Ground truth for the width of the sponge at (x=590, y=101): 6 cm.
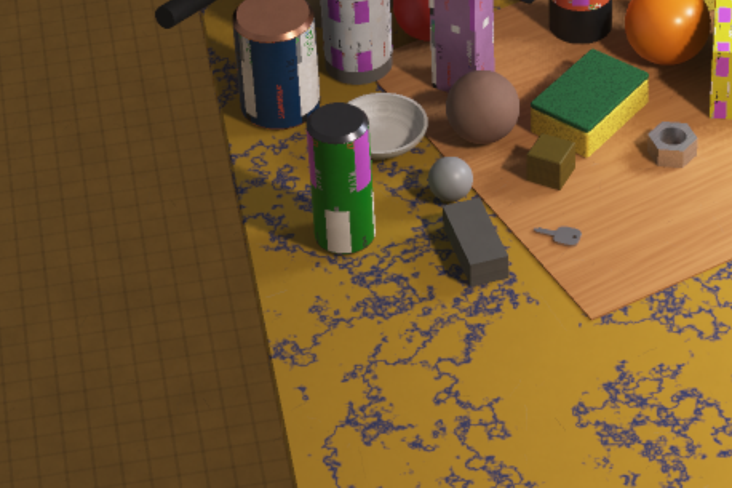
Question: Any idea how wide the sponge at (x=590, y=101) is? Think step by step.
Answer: Actual size ≈ 6.0 cm (from the question)
Answer: 6.0 cm
